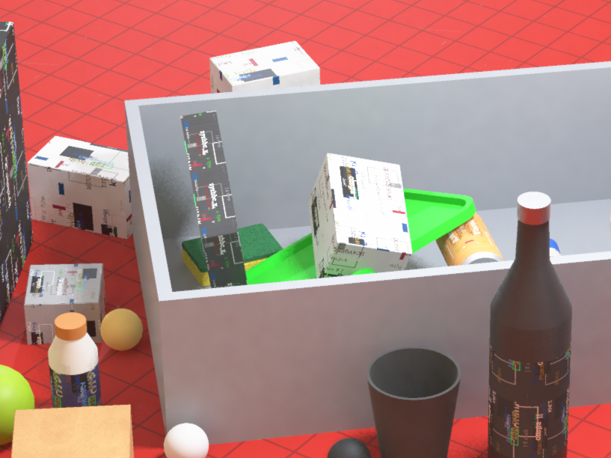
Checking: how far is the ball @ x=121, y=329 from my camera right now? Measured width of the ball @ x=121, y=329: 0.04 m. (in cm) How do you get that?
Actual size = 4.0 cm (your figure)
Edge pixels: (100, 329), (142, 329)
Size in the image = 142 - 100 = 42 px
Focal length ≈ 2660 px
Depth = focal length * actual size / size in the image = 2660 * 4.0 / 42 = 253.3 cm
